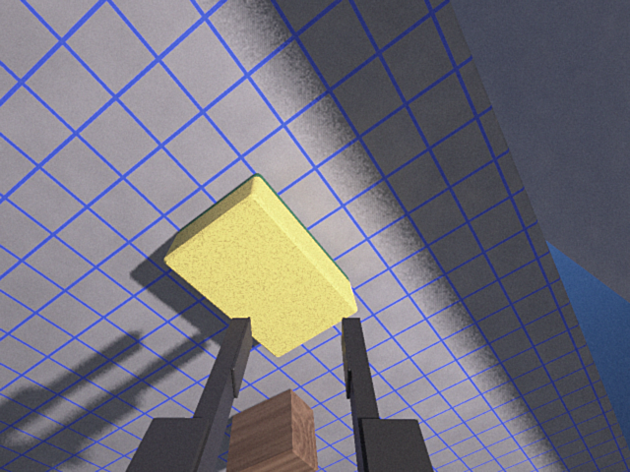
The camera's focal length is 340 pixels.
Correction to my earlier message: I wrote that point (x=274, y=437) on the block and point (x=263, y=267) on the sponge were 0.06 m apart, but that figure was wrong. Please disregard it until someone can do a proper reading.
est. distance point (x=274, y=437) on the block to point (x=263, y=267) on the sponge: 0.17 m
